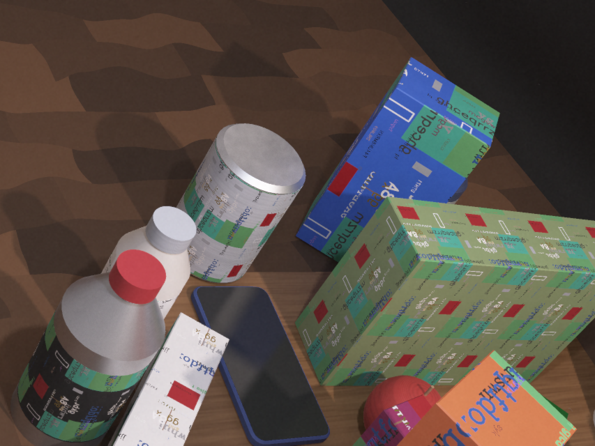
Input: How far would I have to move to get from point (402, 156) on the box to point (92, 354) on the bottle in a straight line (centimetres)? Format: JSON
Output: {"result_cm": 34.7}
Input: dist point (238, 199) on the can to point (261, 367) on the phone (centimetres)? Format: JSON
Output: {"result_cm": 12.5}
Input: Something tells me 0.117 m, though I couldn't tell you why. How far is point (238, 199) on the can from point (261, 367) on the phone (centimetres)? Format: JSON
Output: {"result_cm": 12.5}
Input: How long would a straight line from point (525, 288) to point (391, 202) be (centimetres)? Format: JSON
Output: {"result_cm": 13}
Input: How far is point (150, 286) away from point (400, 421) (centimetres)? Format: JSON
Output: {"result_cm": 20.6}
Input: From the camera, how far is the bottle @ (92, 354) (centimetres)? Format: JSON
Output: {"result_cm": 61.7}
